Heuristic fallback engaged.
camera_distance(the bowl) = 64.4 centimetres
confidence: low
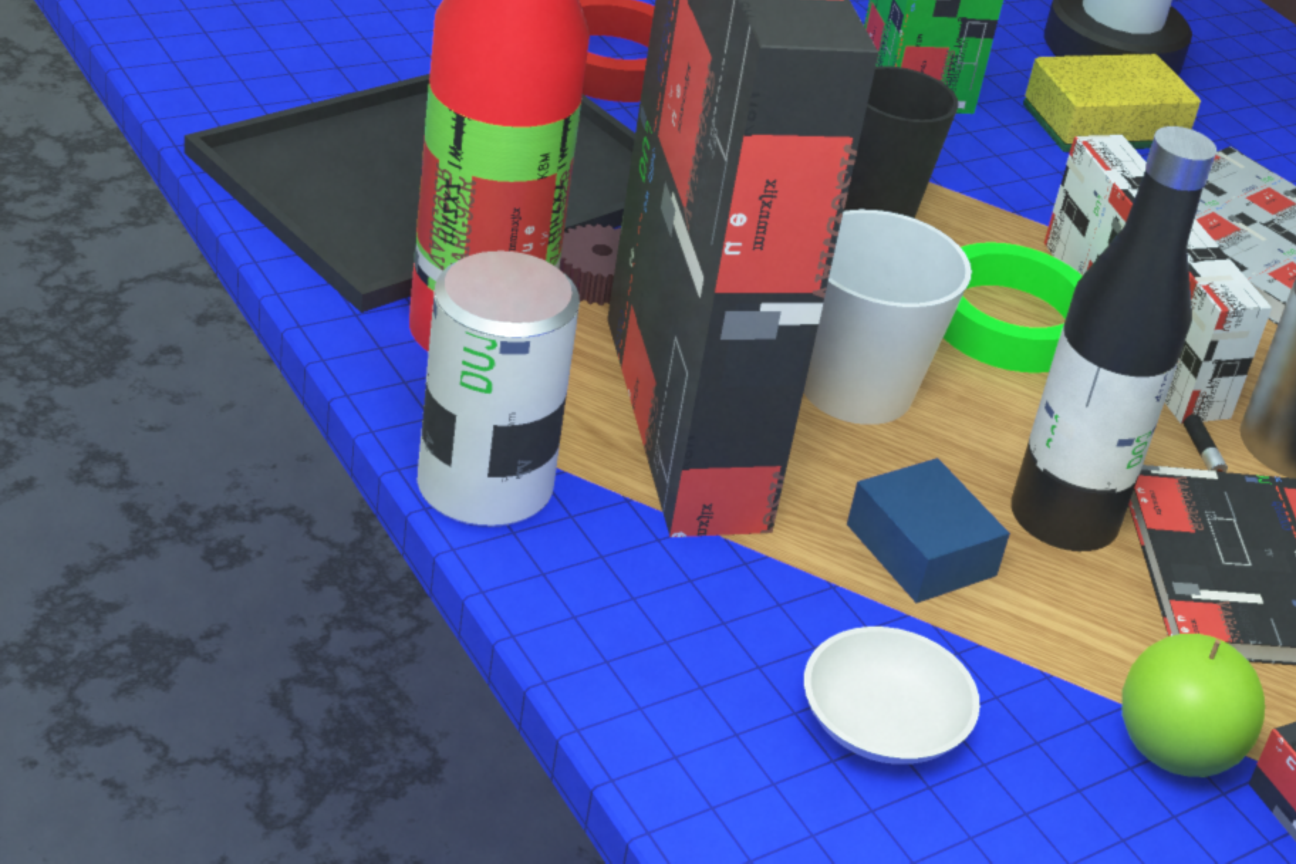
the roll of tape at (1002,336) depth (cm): 117.1
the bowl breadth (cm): 8.1
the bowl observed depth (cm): 94.2
